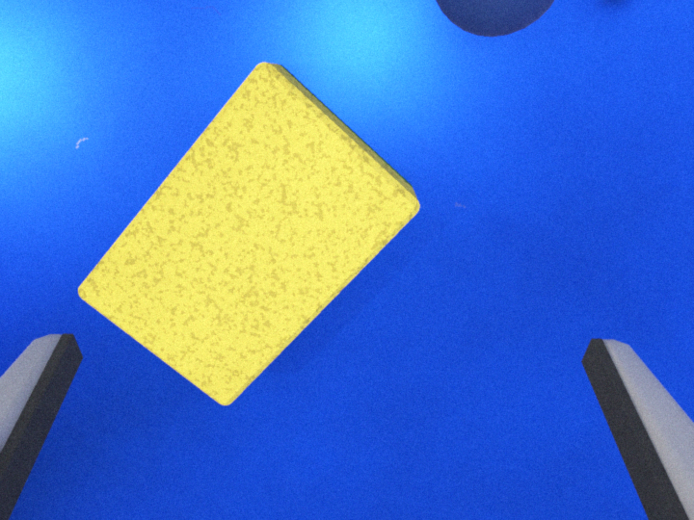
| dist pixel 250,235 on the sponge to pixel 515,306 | 0.107 m. |
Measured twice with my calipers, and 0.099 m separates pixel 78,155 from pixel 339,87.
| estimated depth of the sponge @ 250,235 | 0.183 m. |
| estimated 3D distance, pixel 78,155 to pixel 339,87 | 0.099 m. |
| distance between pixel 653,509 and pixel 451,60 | 0.153 m. |
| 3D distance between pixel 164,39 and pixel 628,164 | 0.168 m. |
